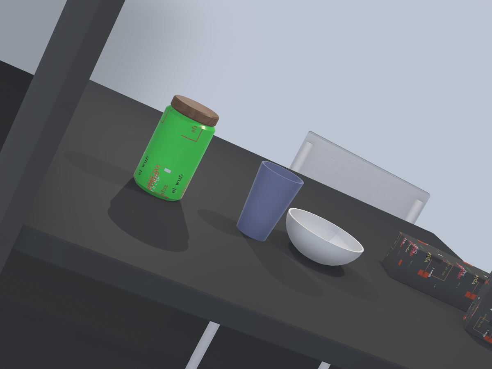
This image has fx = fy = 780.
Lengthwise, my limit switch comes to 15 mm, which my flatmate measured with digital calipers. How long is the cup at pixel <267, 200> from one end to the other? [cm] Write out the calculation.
Depth ~ 114.8 cm
Endpoints: (250, 237), (284, 168)
Apparent size = sqrt((284 - 250)**2 + (237 - 168)**2) = 77 px
True size = depth * apparent size / focal length = 114.8 * 77 / 780 = 11.3 cm
